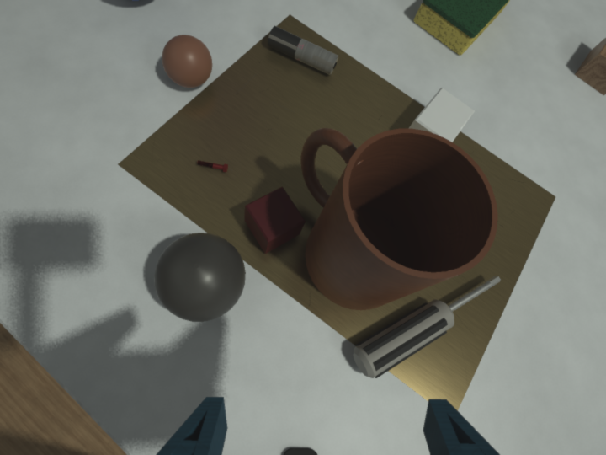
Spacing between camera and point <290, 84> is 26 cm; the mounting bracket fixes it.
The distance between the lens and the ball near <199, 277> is 16.1 cm.
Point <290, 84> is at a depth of 26 cm.
